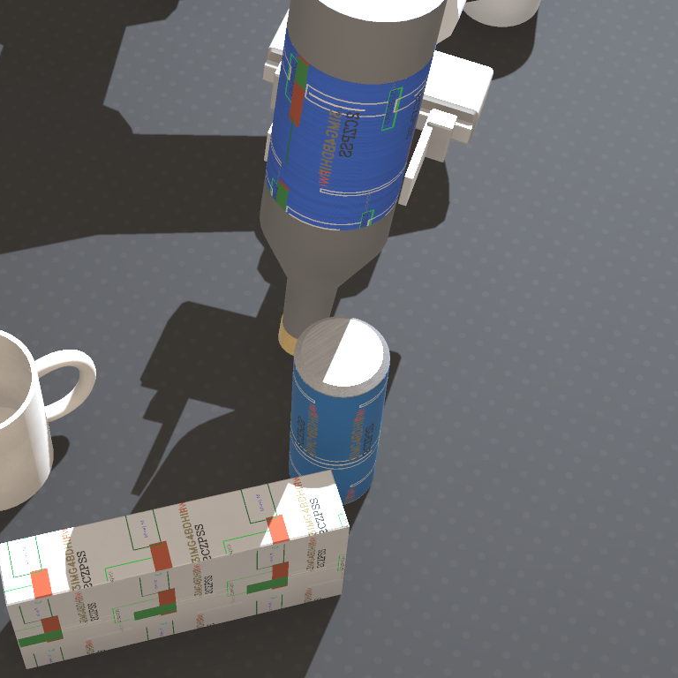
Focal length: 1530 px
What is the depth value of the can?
32.7in.

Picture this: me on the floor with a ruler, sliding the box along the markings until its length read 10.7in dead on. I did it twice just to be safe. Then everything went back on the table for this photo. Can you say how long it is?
10.7in.

